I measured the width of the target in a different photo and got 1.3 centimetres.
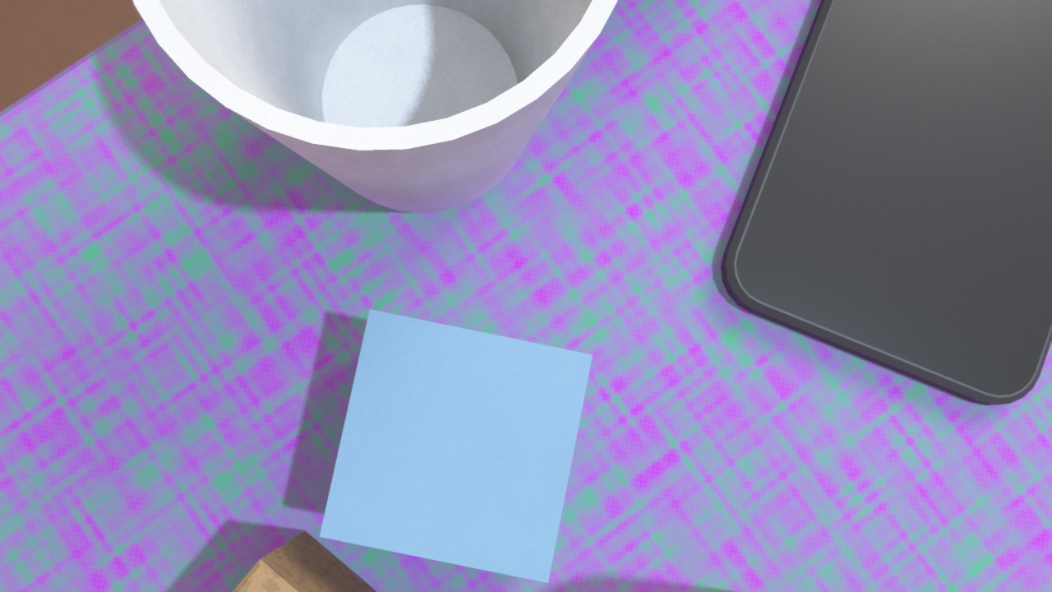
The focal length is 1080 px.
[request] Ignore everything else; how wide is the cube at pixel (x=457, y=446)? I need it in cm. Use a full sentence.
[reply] The width of the cube at pixel (x=457, y=446) is 4.1 centimetres.
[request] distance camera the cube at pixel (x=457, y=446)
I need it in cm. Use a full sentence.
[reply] Along the camera's viewing axis, the cube at pixel (x=457, y=446) is 19.4 centimetres out.
